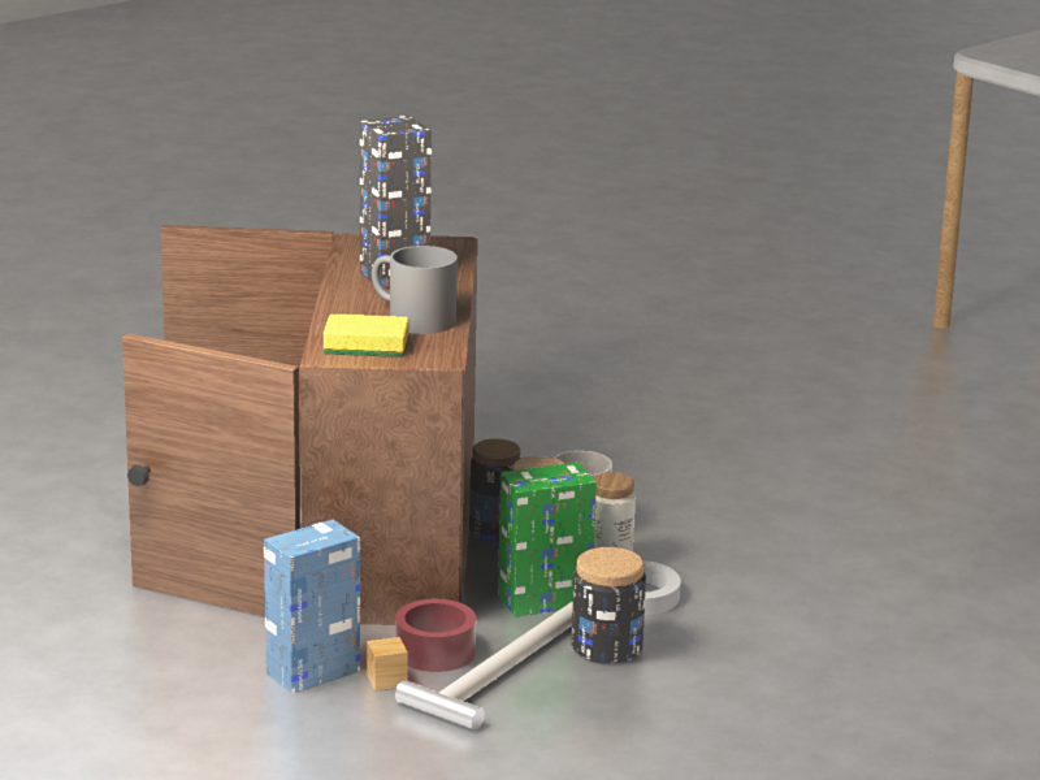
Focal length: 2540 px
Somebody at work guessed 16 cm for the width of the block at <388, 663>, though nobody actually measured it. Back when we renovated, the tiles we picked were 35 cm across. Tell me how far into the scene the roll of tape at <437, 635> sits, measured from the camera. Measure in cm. 307
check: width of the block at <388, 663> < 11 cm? yes
